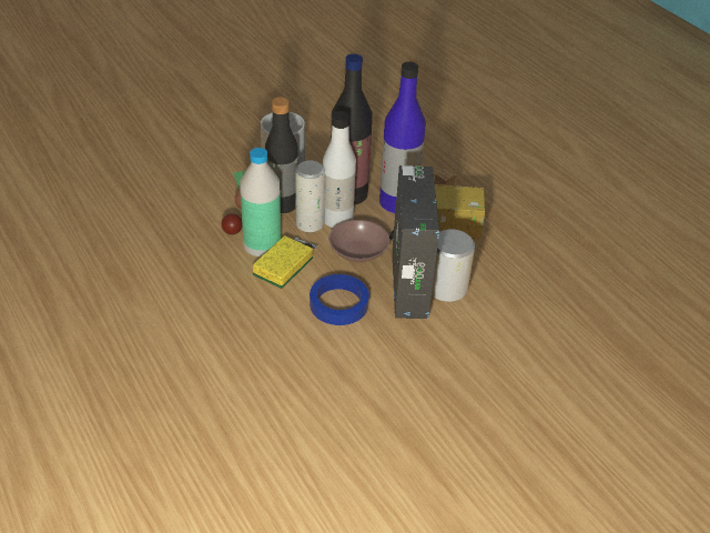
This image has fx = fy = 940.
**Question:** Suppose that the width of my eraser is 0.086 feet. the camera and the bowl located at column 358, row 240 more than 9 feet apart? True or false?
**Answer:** False

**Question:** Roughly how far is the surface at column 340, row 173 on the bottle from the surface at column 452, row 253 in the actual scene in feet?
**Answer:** 1 foot

